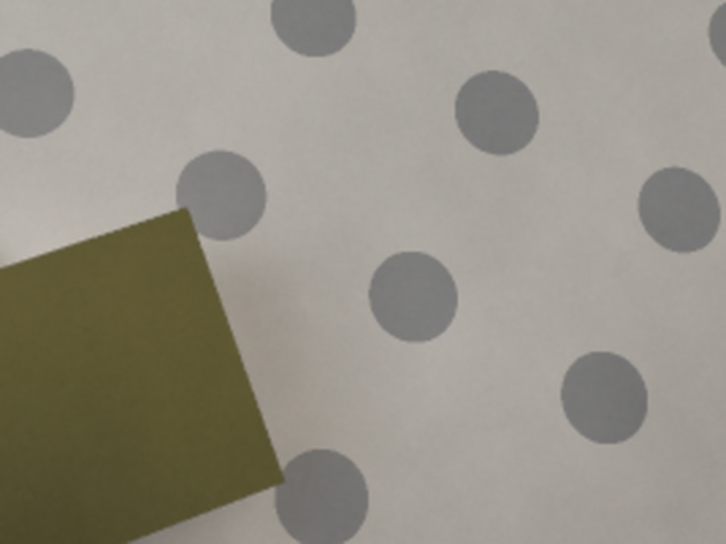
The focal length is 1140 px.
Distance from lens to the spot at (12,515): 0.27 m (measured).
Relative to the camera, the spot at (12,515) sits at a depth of 0.27 m.
